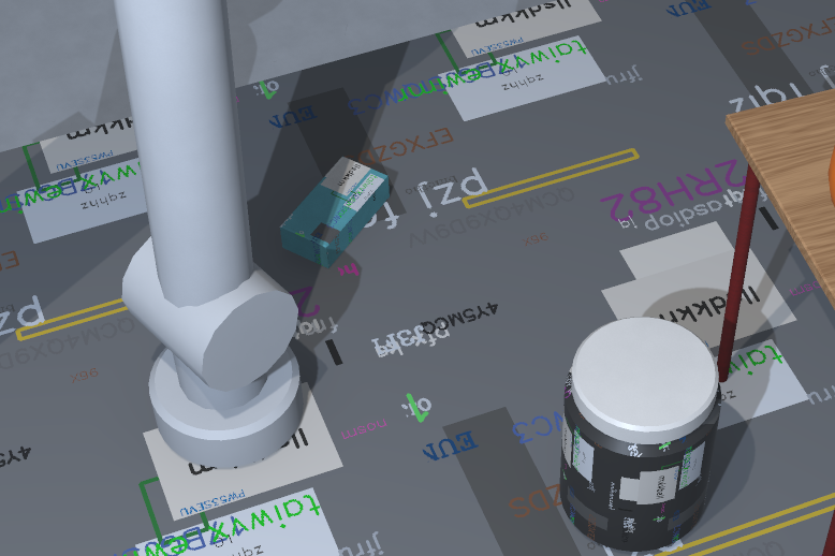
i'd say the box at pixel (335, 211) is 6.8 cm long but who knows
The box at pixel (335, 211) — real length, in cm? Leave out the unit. 7.6
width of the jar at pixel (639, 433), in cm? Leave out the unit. 8
